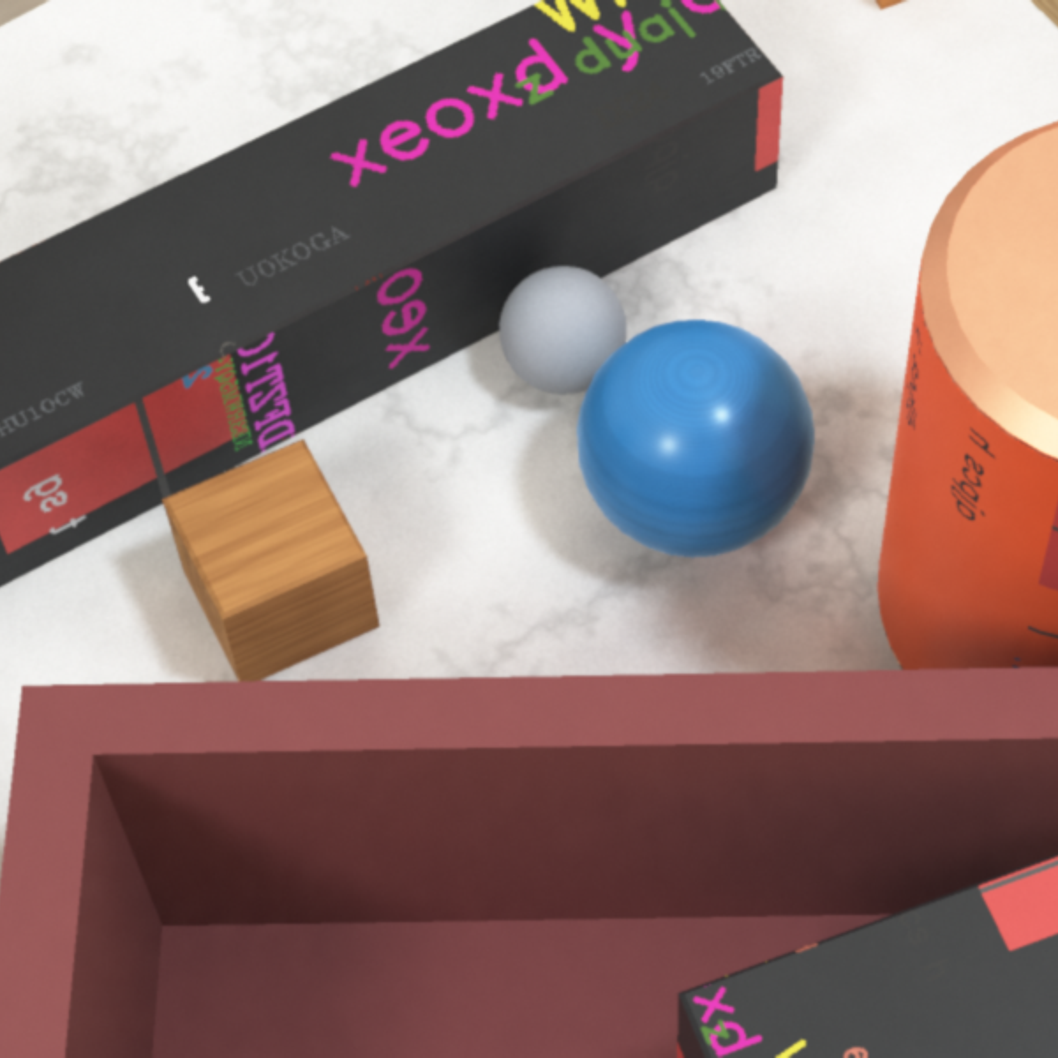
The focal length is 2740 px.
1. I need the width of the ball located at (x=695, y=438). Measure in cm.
roughly 4.5 cm
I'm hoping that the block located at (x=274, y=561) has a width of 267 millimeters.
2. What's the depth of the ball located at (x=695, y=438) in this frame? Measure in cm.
roughly 51.1 cm
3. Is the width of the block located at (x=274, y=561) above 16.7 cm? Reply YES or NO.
NO
